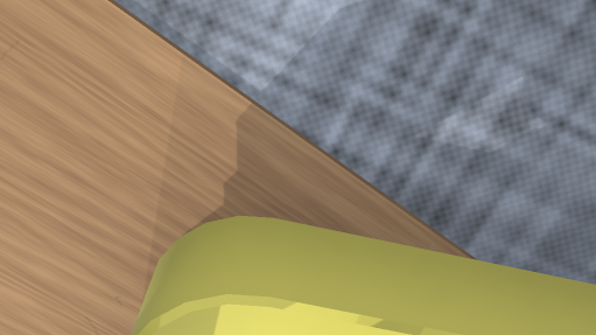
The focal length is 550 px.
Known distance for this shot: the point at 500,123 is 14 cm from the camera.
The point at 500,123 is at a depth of 14 cm.
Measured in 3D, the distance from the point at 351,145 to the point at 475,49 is 4 cm.
